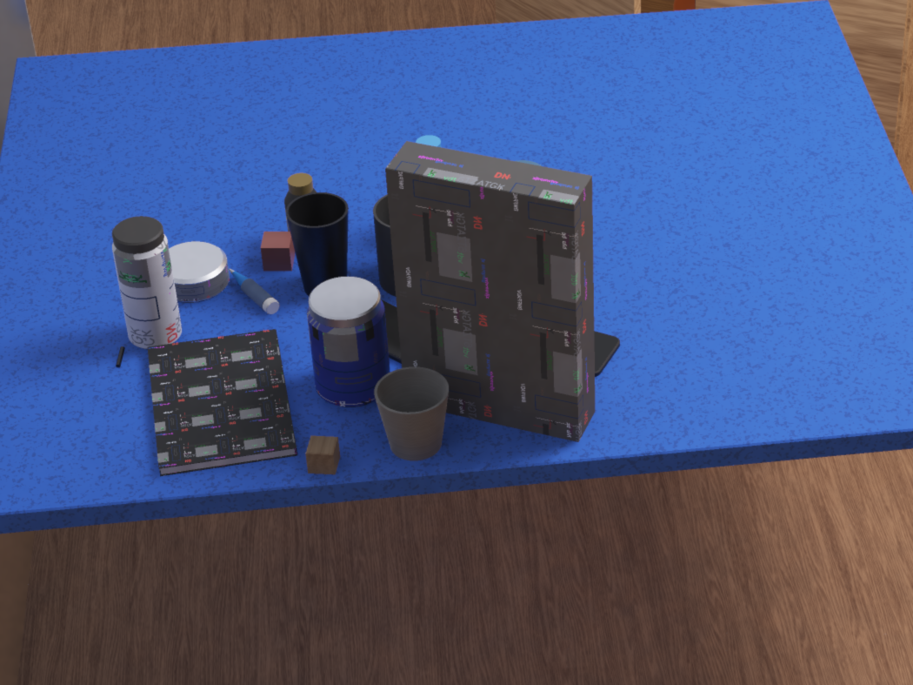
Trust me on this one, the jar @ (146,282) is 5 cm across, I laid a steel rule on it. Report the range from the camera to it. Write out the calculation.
Physical size ~ 5.0 cm (your figure)
Opposite edges: (119, 286), (173, 276)
Apparent size = sqrt((173 - 119)**2 + (286 - 276)**2) = 55 px
Focal length ~ 2130 px
Distance from the camera = focal length * physical size / apparent size = 2130 * 5.0 / 55 = 193.6 cm
